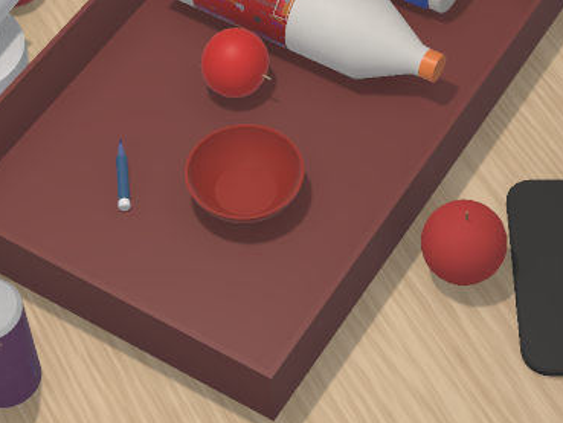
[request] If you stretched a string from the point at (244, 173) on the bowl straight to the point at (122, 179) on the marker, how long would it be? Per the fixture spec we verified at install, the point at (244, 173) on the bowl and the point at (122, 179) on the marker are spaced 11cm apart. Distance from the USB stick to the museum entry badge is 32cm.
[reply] 11cm
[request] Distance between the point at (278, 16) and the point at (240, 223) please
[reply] 21cm
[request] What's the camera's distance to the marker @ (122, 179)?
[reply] 146cm
